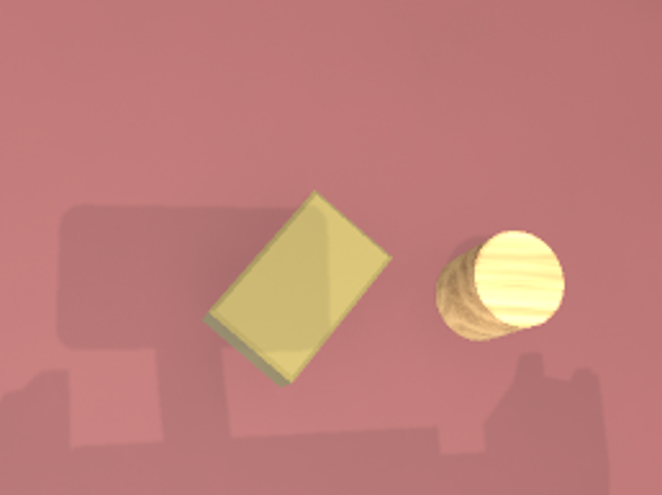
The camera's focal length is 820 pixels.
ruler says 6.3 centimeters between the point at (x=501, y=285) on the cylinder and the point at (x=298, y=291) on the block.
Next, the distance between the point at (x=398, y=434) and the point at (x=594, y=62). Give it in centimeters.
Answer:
approx. 16.7 centimeters
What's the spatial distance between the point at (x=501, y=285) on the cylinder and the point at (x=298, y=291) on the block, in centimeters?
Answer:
6.3 centimeters
